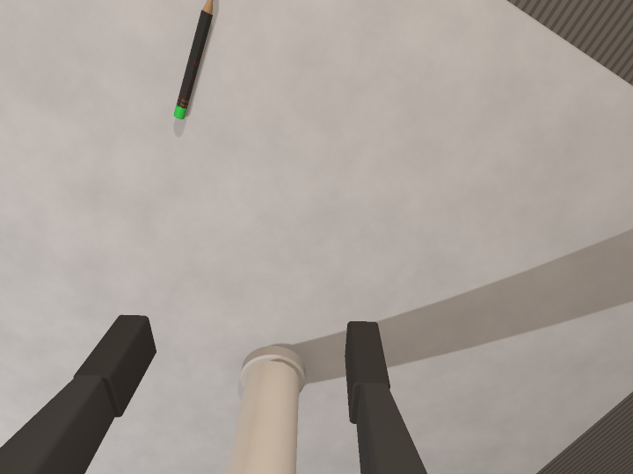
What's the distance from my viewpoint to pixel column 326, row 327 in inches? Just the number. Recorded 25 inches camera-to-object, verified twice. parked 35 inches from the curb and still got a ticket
25
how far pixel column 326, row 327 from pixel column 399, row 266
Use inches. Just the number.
6.5
